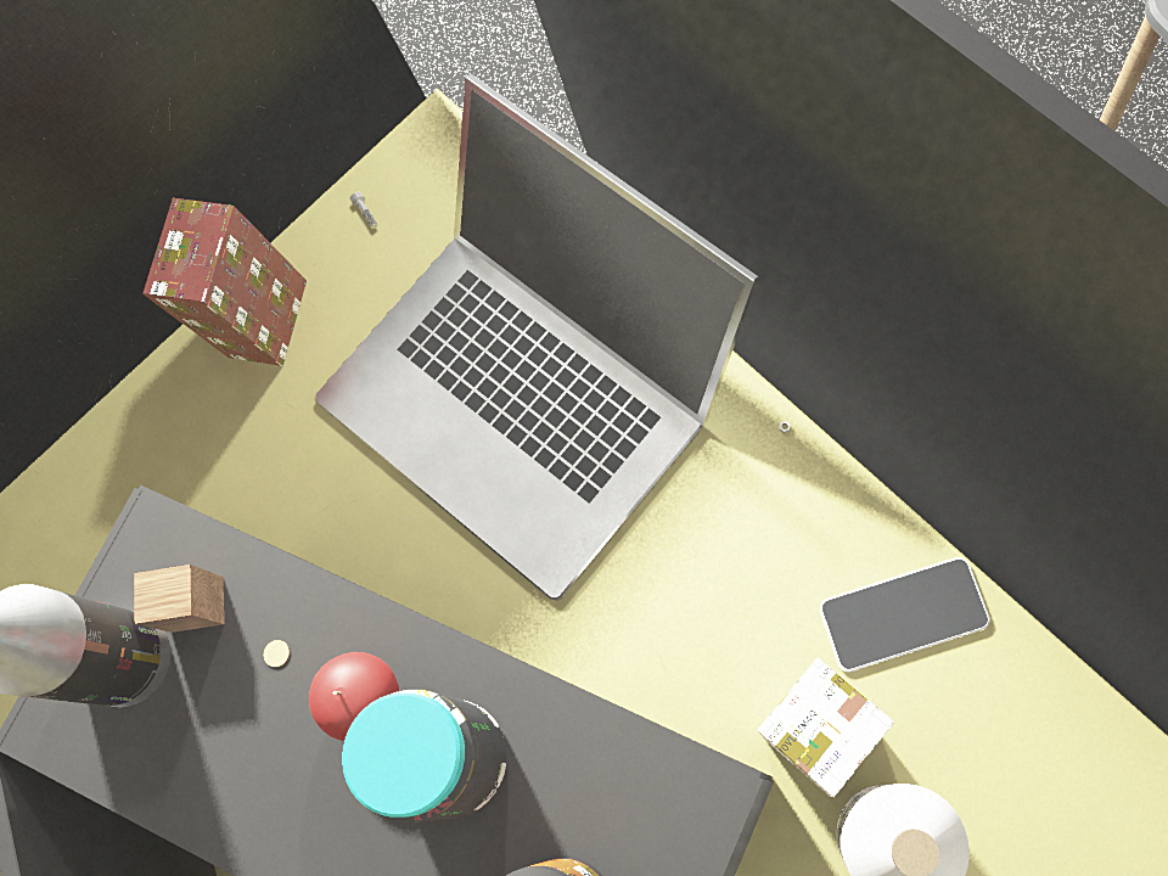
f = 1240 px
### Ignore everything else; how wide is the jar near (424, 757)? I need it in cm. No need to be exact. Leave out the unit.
8

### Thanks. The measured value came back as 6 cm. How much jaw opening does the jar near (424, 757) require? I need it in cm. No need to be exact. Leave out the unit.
6

